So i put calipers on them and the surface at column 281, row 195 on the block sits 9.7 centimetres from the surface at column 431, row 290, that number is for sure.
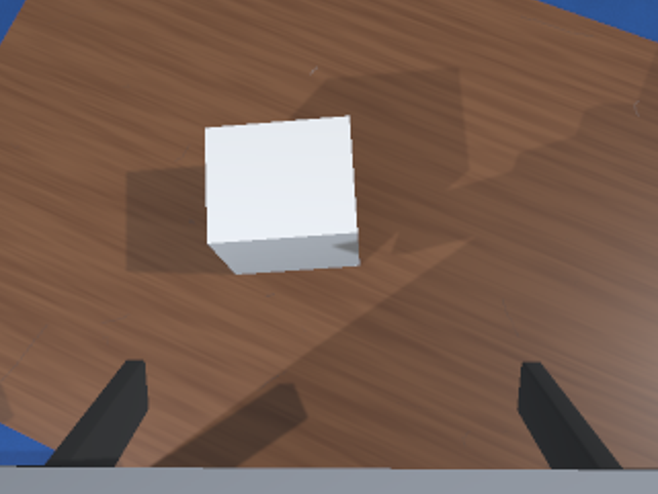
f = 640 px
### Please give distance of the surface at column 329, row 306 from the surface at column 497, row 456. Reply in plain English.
The segment joining the surface at column 329, row 306 and the surface at column 497, row 456 has a length of 11 centimetres.

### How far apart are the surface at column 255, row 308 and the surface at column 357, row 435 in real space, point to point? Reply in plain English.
A straight line from the surface at column 255, row 308 to the surface at column 357, row 435 would be 8.3 centimetres long.

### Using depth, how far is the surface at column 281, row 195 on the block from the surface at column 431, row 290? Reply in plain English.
The vector from the surface at column 281, row 195 on the block to the surface at column 431, row 290 has a length of 9.7 centimetres.

